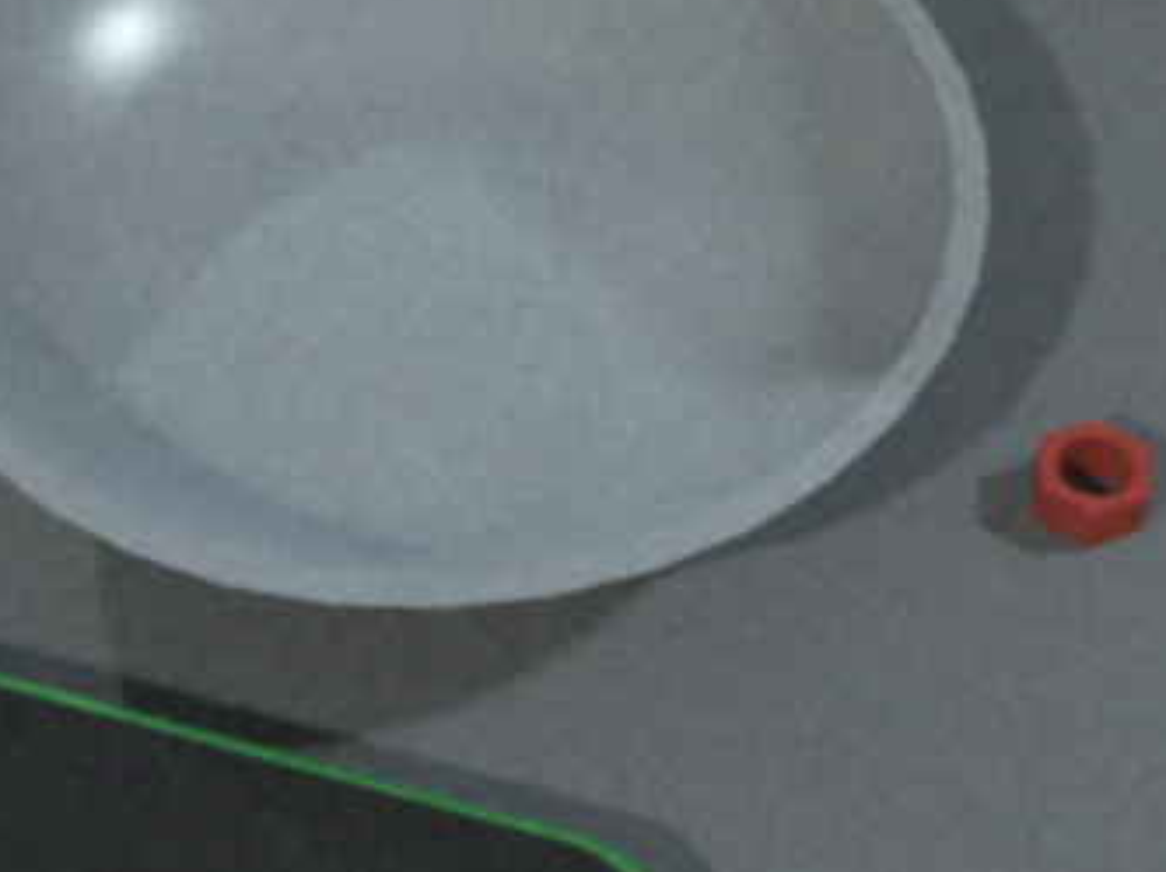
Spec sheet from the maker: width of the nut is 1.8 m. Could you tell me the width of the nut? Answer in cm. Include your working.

1.8 m can't be right, so I'll go by the picture.
Distance from the camera ≈ 27.0 cm
Opposite edges: (1034, 483), (1150, 483)
Size in pixels = 1150 - 1034 = 116 px
Focal length ≈ 3080 px
Actual size = distance from the camera * size in pixels / focal length = 27.0 * 116 / 3080 = 1.0 cm
